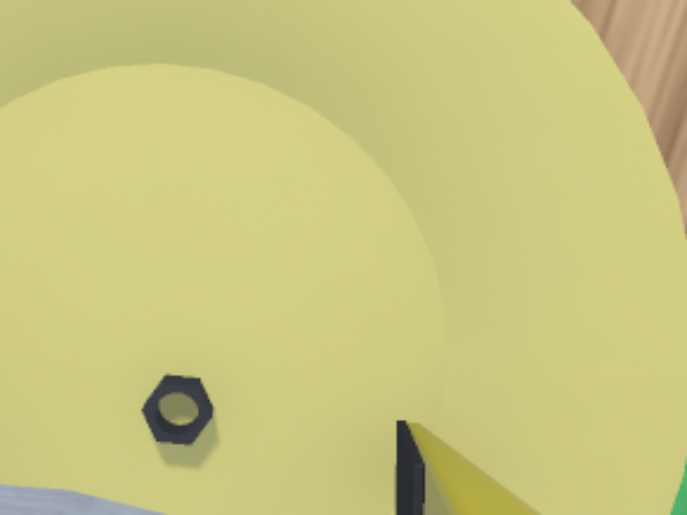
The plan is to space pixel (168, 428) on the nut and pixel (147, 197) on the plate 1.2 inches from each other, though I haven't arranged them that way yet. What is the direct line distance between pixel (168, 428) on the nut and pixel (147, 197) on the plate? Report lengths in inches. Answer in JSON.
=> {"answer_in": 1.5}
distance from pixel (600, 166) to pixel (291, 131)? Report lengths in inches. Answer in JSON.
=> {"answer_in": 1.9}
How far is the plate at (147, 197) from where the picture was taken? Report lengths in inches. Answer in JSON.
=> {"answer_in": 5.9}
